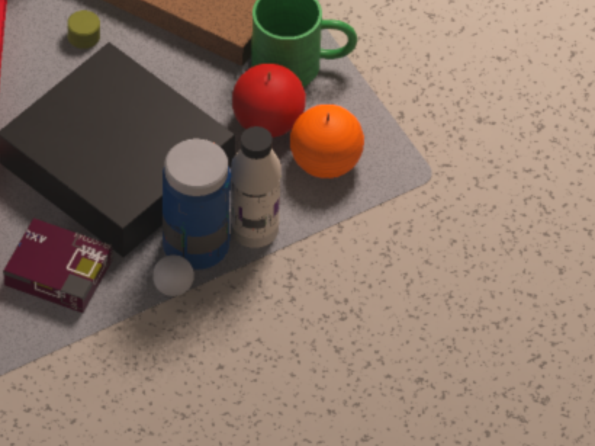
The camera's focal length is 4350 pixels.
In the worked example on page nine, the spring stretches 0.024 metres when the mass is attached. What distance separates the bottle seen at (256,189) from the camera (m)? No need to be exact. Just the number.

4.2

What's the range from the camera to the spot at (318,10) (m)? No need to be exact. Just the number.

4.4

